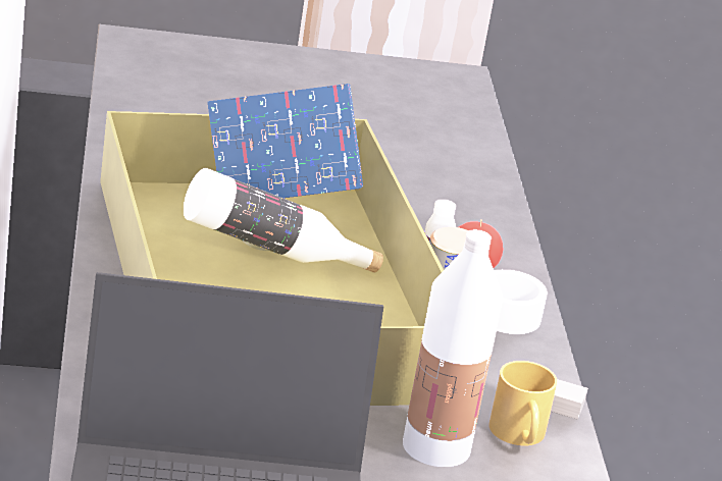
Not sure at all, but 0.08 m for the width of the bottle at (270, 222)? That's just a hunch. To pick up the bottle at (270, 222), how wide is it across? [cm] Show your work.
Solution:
Distance ≈ 281.5 cm
Opposite edges: (275, 252), (294, 202)
Apparent span = √((294 − 275)² + (252 − 202)²) = 53 px
Focal length ≈ 2000 px
Actual span = distance × apparent span / focal length = 281.5 × 53 / 2000 = 7.5 cm
